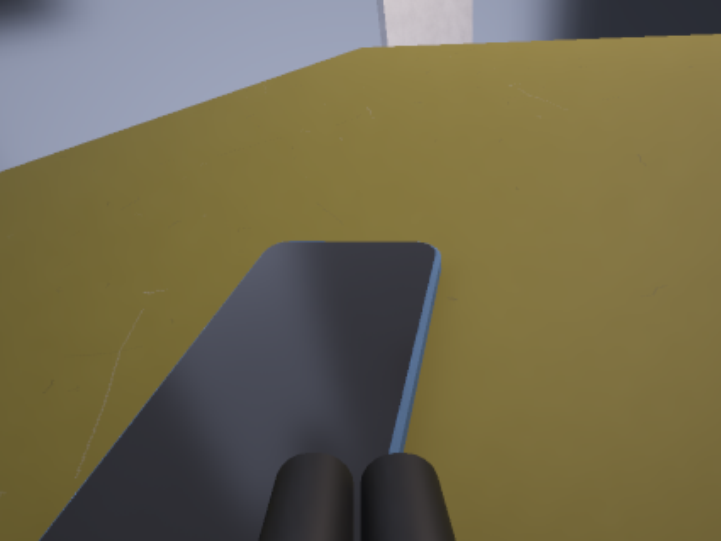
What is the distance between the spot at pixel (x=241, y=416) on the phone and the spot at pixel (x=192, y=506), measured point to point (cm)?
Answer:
2.5 centimetres
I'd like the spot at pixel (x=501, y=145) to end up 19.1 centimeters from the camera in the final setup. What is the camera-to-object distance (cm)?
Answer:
28.3 centimetres
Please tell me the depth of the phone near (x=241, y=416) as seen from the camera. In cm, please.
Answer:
12.3 centimetres
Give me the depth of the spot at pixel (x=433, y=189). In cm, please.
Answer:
24.5 centimetres
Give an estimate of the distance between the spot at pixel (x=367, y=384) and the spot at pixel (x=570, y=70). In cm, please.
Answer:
39 centimetres
